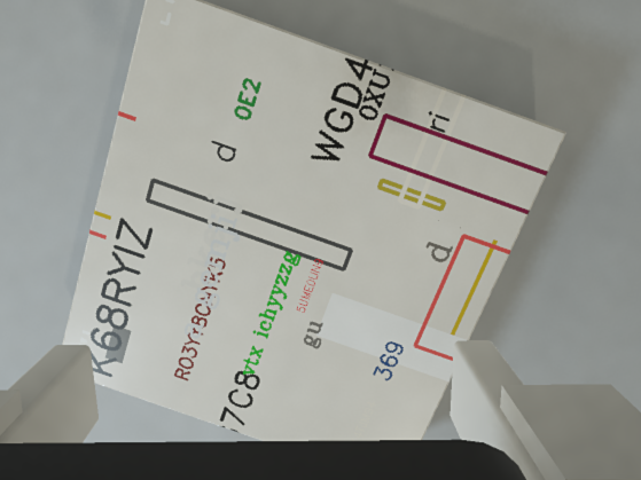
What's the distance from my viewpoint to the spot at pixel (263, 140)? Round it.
approximately 20 cm
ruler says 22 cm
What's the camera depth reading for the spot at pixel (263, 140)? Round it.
22 cm
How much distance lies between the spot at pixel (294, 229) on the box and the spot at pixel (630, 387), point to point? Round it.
approximately 18 cm
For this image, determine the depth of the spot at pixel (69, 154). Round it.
approximately 26 cm
